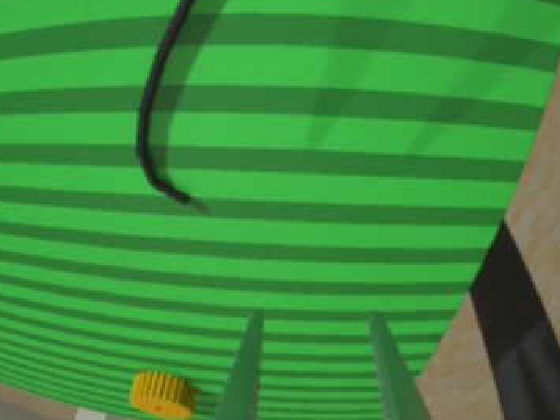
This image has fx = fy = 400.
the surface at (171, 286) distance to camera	18.9 centimetres
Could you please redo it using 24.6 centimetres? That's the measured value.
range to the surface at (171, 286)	24.6 centimetres
